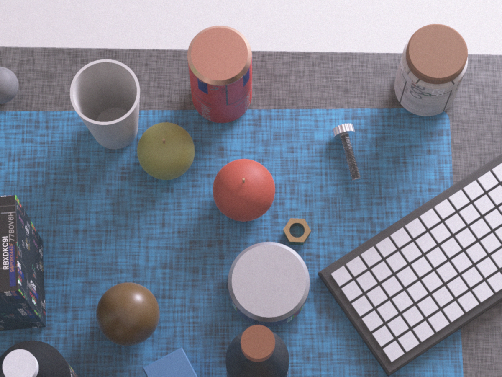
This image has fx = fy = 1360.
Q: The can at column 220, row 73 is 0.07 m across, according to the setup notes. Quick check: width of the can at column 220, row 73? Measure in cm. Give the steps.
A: Real size = 7.0 cm (your figure)
No estimate is needed, so the answer is 7.0 cm.
